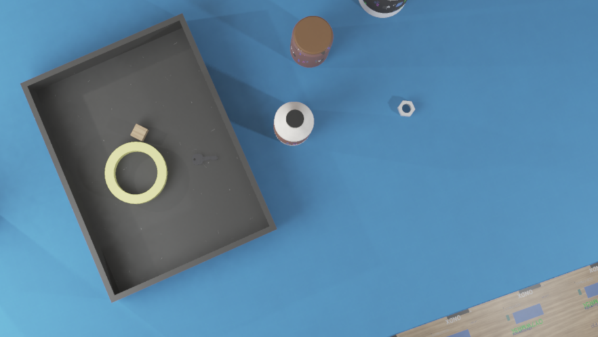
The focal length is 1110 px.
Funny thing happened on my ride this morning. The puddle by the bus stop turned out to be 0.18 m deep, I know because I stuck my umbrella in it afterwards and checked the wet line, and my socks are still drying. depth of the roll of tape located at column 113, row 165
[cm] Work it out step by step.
Real size ~ 10.7 cm
Opposite edges: (114, 151), (158, 195)
Size in pixels = sqrt((158 - 114)**2 + (195 - 151)**2) = 62 px
Distance from the camera = focal length * real size / size in pixels = 1110 * 10.7 / 62 = 191.6 cm
